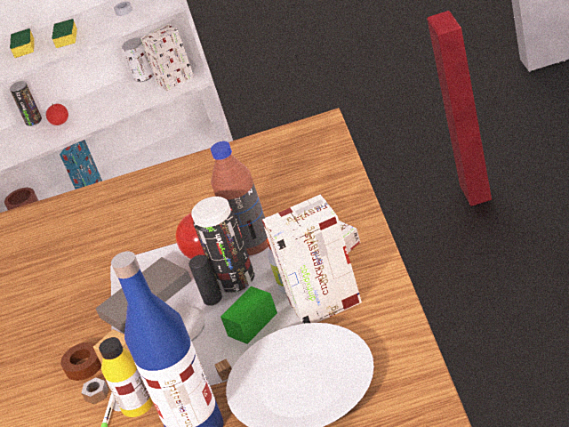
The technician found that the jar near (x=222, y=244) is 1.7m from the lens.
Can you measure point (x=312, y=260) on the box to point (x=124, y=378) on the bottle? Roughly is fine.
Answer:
0.3m
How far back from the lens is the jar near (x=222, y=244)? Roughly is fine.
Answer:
1.7m
